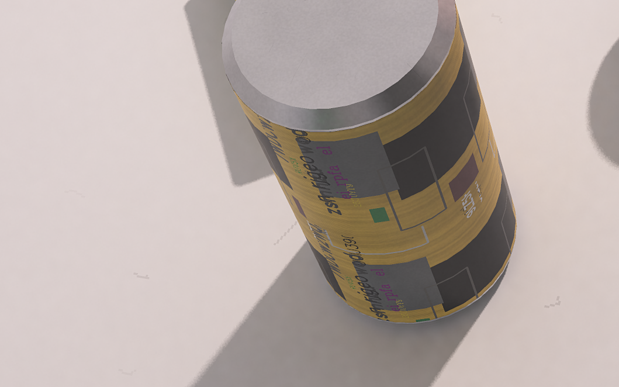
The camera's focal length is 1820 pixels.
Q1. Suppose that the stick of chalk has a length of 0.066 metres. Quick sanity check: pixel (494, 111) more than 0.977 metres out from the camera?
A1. No.

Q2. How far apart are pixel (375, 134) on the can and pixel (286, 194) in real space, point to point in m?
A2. The 3D distance between pixel (375, 134) on the can and pixel (286, 194) comes to 0.06 metres.

